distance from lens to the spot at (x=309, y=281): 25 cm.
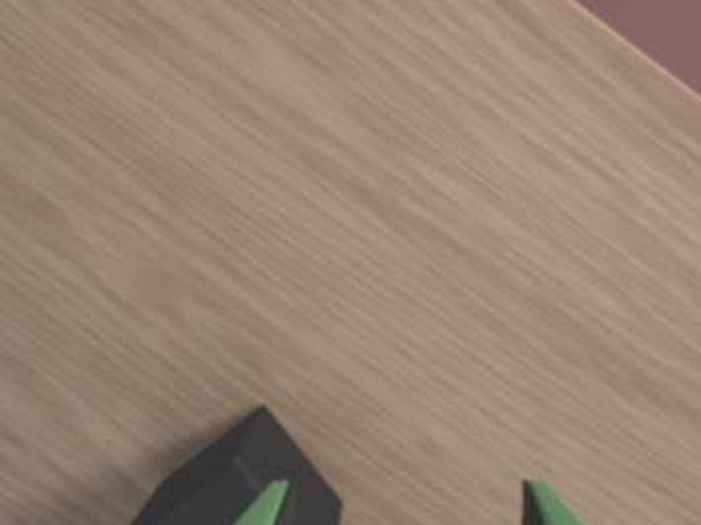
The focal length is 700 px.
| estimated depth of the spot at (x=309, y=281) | 25 cm |
